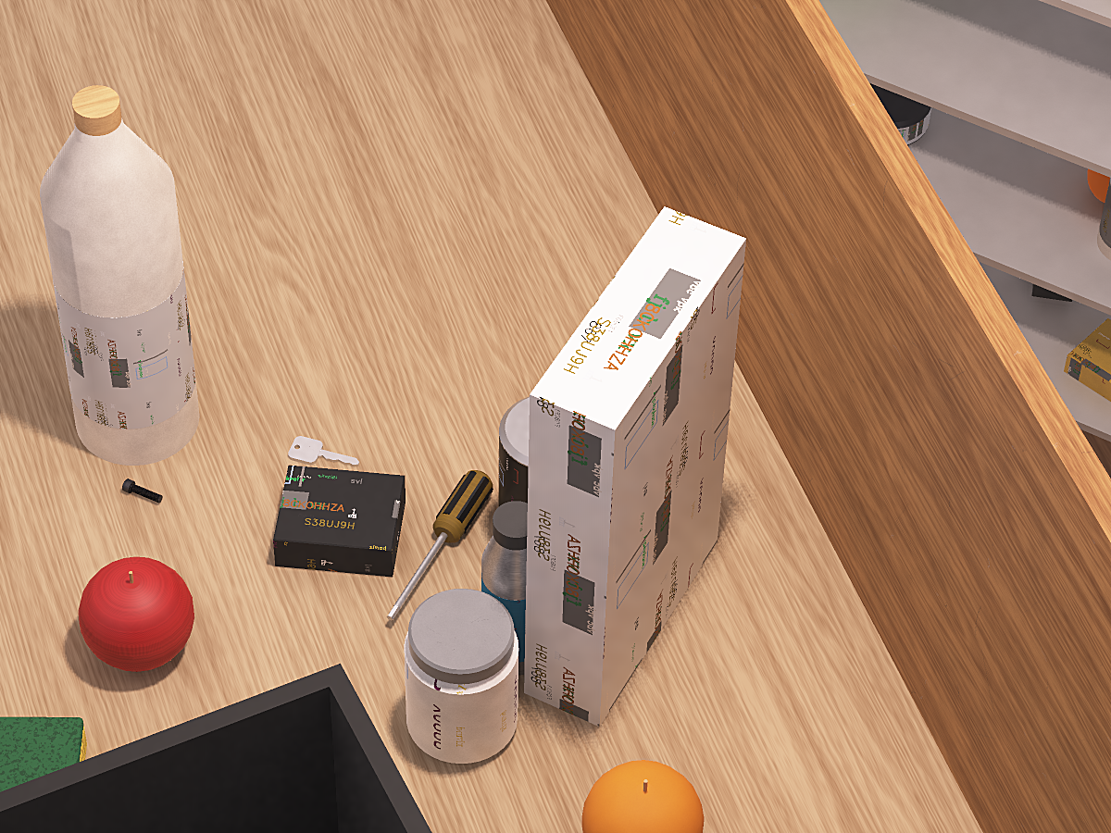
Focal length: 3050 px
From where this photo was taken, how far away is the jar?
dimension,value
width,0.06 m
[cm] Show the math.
True size ~ 6.0 cm (from the question)
Endpoints: (405, 676), (518, 676)
Size in pixels = 518 - 405 = 113 px
Distance from the camera = focal length * true size / size in pixels = 3050 * 6.0 / 113 = 161.9 cm
